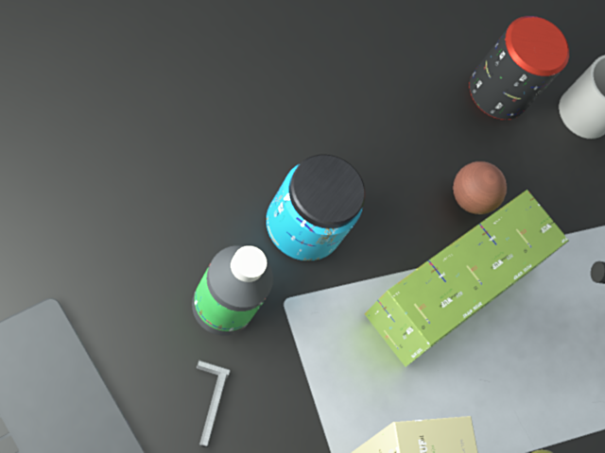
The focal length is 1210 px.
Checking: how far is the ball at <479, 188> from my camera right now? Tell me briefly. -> About 50.2 inches.
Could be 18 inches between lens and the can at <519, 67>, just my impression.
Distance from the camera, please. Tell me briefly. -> Looks like 50.6 inches.
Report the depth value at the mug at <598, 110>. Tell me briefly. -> 53.2 inches from the camera.
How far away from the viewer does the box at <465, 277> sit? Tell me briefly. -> Around 47.4 inches.
